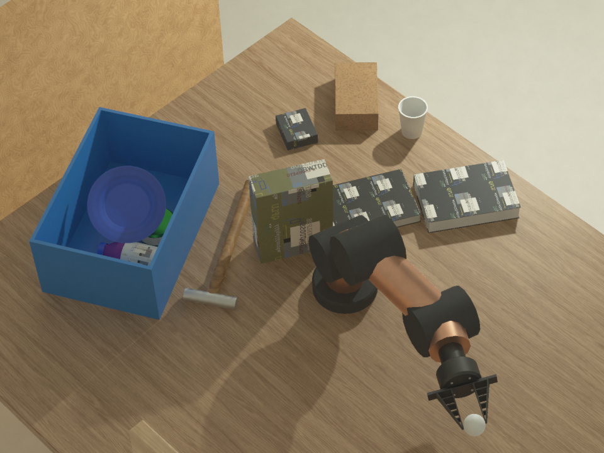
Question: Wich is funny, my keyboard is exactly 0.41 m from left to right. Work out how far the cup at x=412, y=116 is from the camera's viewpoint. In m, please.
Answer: 3.48

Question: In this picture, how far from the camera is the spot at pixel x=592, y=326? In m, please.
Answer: 3.14

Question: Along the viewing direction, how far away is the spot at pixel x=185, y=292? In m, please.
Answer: 3.19

